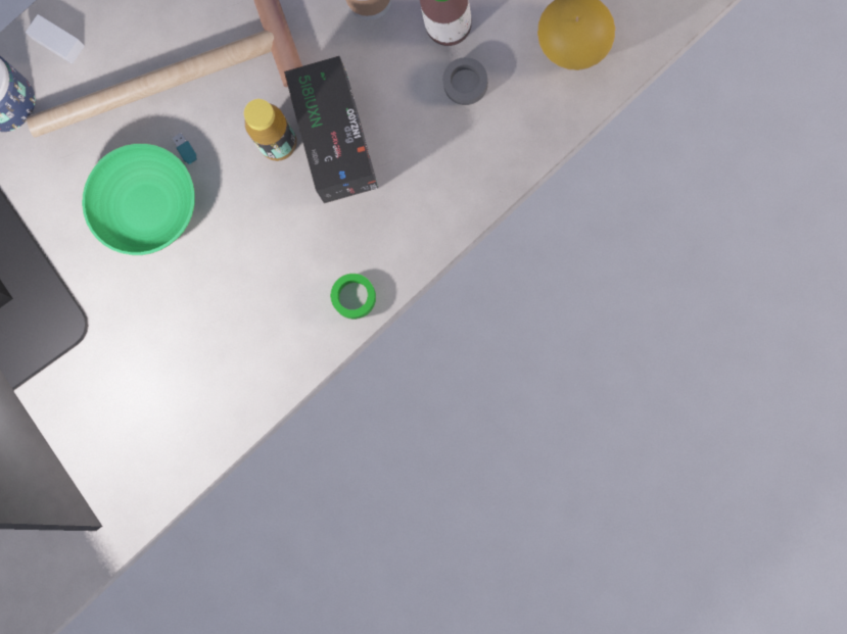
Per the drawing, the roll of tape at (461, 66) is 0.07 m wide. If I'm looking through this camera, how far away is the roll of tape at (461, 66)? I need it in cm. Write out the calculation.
Physical size = 7.0 cm (given)
Opposite edges: (442, 81), (487, 81)
Size in pixels = 487 - 442 = 45 px
Focal length ≈ 1680 px
Depth = focal length · physical size / size in pixels = 1680 · 7.0 / 45 = 261.3 cm
